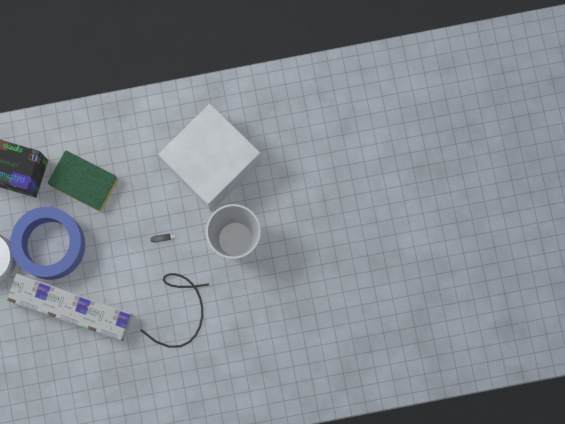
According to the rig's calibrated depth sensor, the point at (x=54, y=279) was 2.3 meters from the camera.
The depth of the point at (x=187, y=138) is 2.2 meters.
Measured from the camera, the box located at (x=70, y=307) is 2.3 meters away.
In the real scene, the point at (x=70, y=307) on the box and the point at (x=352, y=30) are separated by 1.2 meters, point to point.
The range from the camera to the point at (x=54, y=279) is 2.3 meters.
